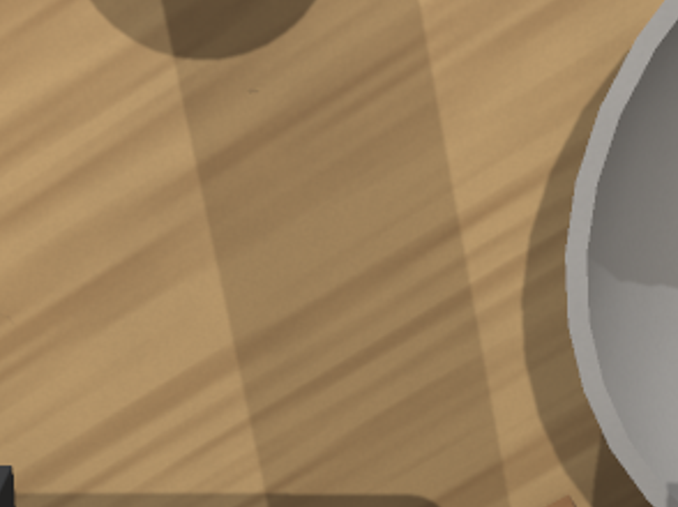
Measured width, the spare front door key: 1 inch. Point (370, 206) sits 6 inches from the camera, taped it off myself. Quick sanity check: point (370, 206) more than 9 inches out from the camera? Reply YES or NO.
NO
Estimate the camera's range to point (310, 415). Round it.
The camera sees point (310, 415) at a depth of 6 inches.
